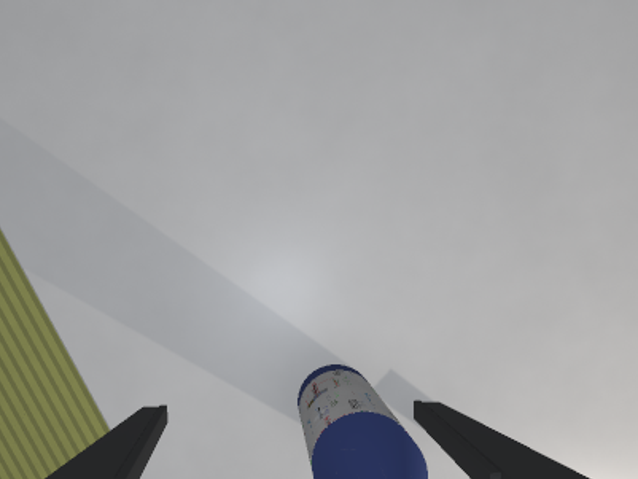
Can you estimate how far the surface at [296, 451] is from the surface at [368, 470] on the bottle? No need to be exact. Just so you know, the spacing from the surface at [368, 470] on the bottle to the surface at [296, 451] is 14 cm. You said it's 14 cm.
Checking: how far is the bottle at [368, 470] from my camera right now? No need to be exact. Depth: 19 cm.
